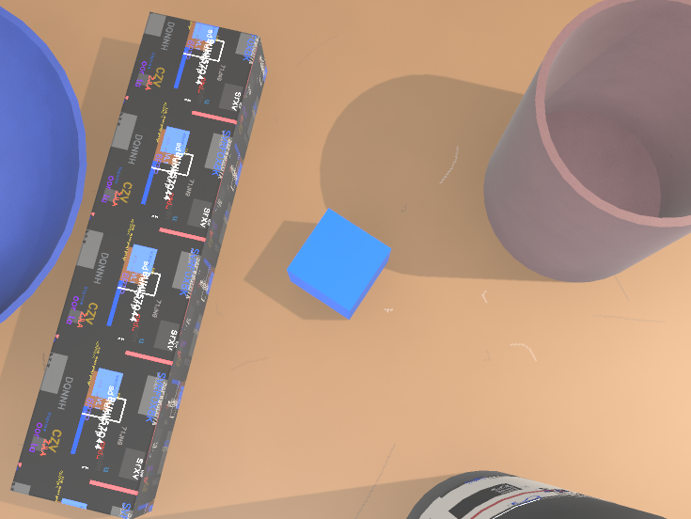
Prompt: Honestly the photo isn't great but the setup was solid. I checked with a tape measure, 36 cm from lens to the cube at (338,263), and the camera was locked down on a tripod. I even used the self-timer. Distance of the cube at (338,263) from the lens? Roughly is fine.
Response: 36 cm

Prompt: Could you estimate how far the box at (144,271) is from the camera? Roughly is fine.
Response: about 35 cm

